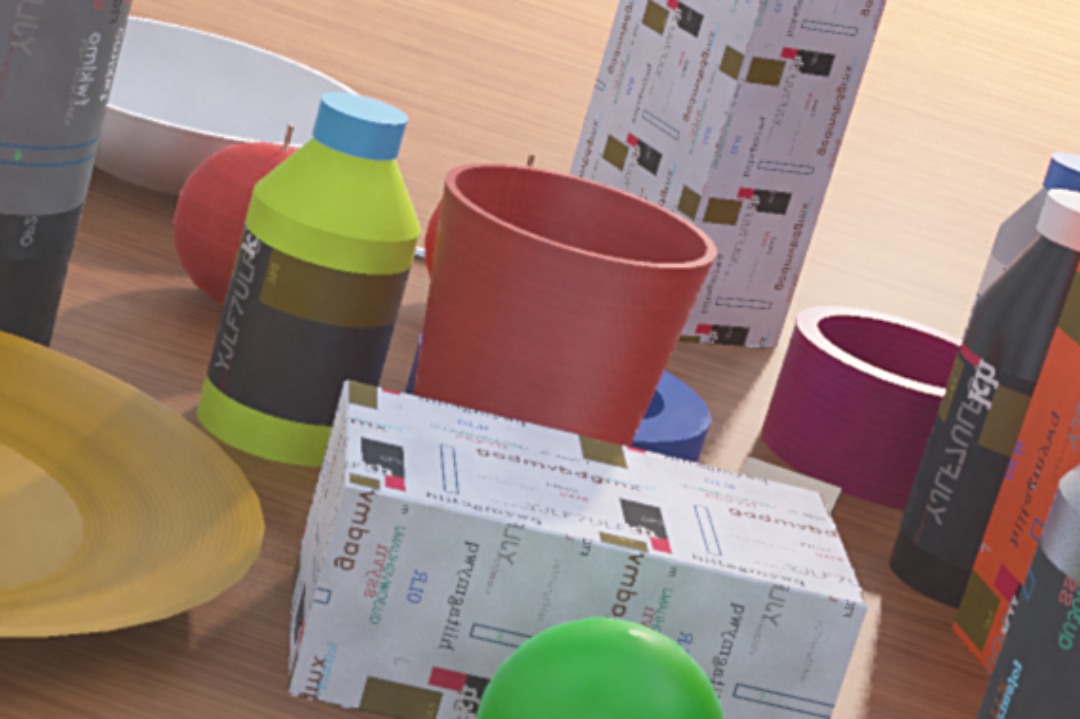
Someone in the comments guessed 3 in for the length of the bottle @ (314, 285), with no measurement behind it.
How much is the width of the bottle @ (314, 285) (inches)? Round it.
2 in
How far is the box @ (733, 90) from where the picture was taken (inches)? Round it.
48 in
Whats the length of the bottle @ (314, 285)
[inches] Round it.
5 in
